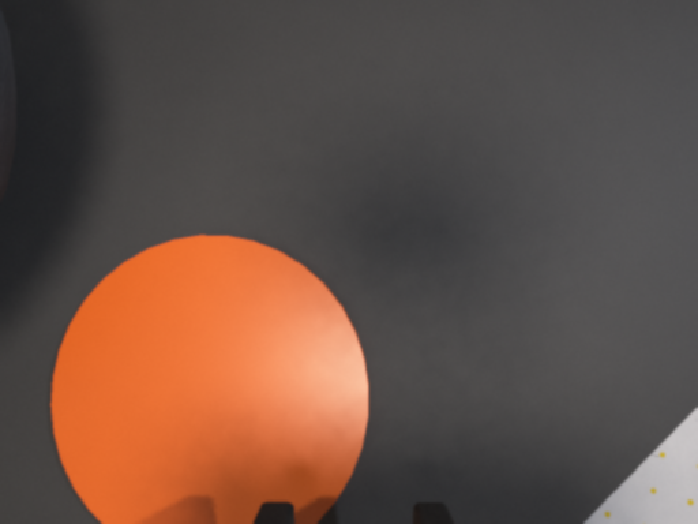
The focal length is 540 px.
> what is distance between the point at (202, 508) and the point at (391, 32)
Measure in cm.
14.9 cm
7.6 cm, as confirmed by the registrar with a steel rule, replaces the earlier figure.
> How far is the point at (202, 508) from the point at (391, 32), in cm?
7.6 cm
